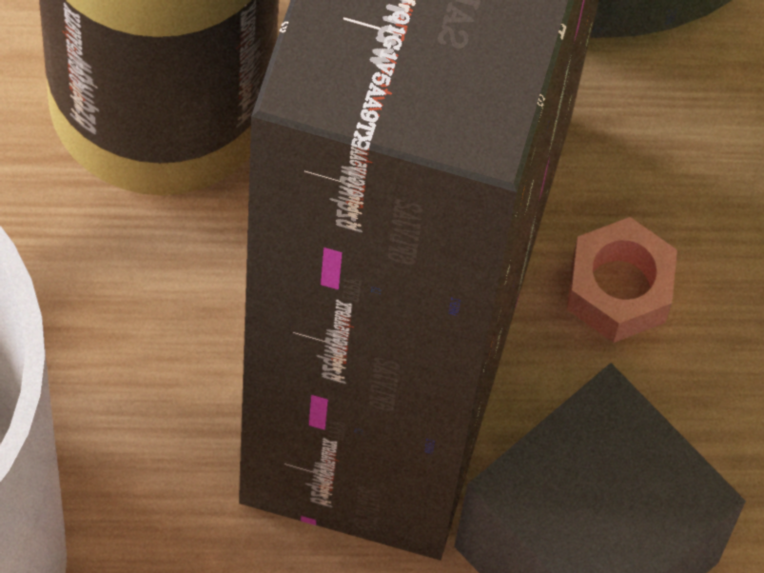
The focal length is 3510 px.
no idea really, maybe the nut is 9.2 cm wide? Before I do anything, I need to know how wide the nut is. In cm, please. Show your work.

Depth ≈ 66.9 cm
Edges: (571, 274), (672, 285)
Span in pixels = √((672 − 571)² + (285 − 274)²) = 102 px
Real span = depth × span in pixels ÷ focal length = 66.9 × 102 ÷ 3510 = 1.9 cm
